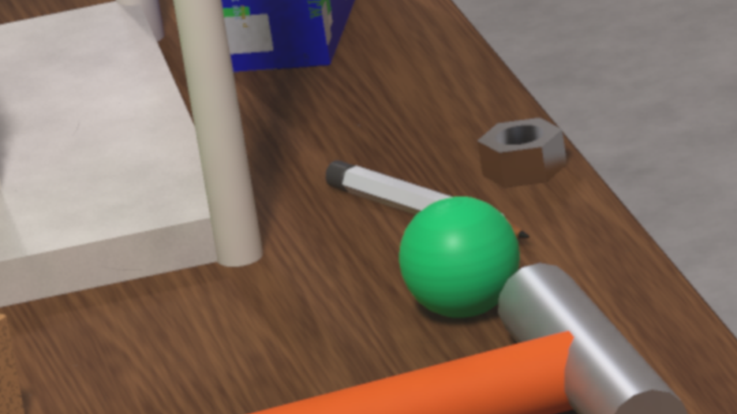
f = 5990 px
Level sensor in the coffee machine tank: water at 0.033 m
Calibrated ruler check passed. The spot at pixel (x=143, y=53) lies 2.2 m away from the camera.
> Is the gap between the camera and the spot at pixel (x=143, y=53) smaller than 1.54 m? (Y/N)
N
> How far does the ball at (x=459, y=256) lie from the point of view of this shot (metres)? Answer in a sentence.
Along the camera's viewing axis, the ball at (x=459, y=256) is 1.96 m out.
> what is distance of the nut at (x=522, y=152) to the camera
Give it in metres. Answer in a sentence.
The nut at (x=522, y=152) has a depth from the camera of 2.08 m.
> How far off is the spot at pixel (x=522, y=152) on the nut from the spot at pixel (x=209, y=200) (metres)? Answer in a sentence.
The Euclidean distance from the spot at pixel (x=522, y=152) on the nut to the spot at pixel (x=209, y=200) measures 0.11 m.
